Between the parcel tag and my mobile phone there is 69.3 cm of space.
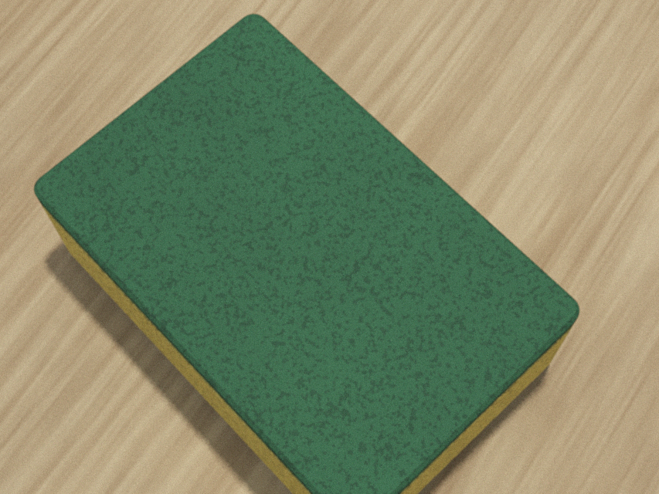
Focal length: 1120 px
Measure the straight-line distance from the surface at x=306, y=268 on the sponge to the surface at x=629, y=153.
10.6 cm
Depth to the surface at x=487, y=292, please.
25.1 cm
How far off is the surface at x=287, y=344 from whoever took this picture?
24.6 cm
